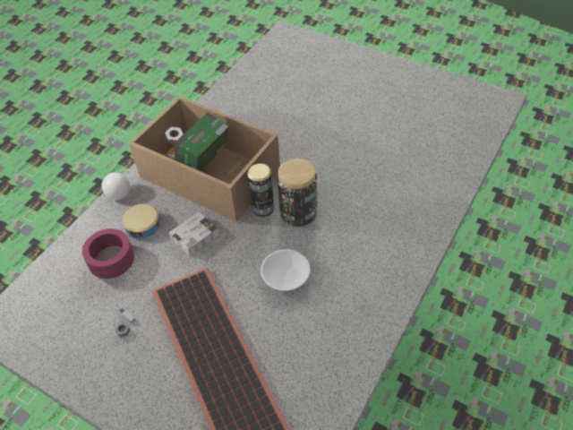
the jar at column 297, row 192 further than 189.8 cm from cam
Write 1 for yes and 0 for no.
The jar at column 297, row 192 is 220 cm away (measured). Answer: 1
